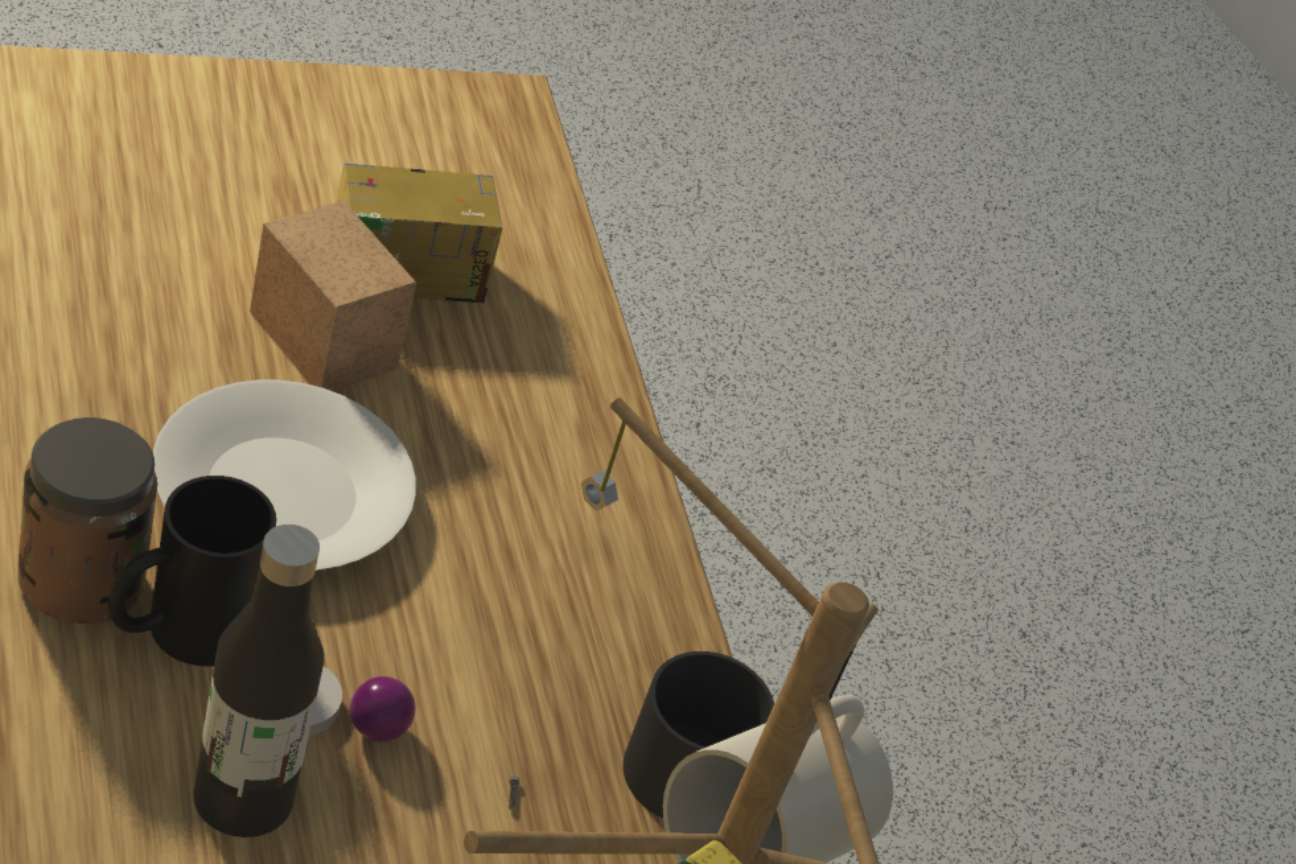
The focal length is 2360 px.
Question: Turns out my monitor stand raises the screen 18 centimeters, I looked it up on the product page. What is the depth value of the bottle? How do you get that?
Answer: Real size ≈ 5.8 cm
Edge pixels: (213, 671), (317, 689)
Apparent size = √((317 − 213)² + (689 − 671)²) = 106 px
Depth = focal length × real size ÷ apparent size = 2360 × 5.8 ÷ 106 = 129.1 cm
